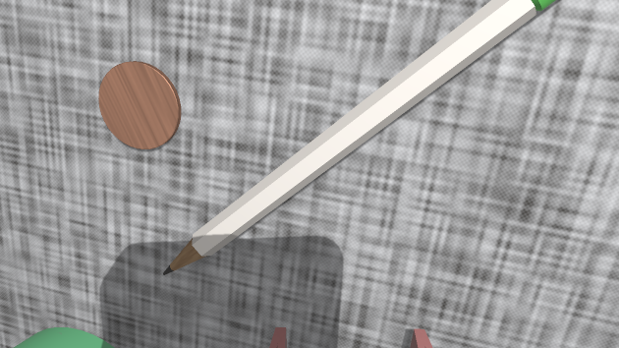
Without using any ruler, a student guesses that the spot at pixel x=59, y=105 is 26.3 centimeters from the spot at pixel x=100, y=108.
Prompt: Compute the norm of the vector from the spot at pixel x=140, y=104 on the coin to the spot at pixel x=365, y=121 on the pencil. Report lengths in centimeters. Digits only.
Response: 6.3

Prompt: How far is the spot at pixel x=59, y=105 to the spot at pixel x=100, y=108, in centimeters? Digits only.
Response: 1.5

